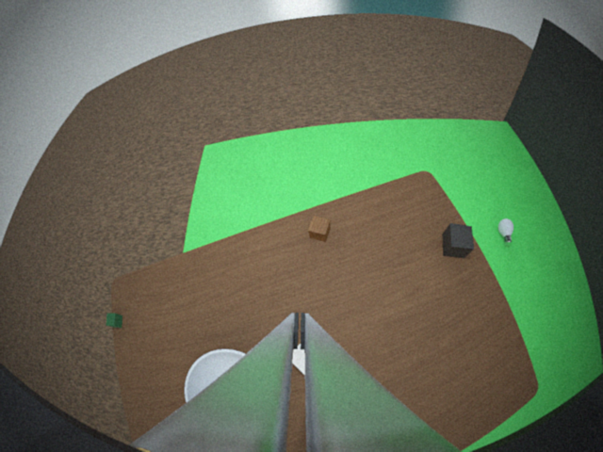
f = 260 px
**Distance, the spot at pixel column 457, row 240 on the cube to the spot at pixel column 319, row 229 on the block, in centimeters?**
18.4 cm

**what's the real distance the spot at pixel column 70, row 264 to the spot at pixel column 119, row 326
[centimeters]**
192.4 cm

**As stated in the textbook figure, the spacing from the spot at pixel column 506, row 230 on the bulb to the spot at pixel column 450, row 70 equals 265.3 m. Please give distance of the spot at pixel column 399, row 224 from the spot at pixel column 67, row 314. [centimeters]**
214.6 cm

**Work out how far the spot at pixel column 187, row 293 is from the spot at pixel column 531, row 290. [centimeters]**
51.8 cm

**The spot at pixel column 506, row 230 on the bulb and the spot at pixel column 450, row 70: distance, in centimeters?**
That 265.3 m doesn't fit this picture. I'd estimate 265.3 cm.

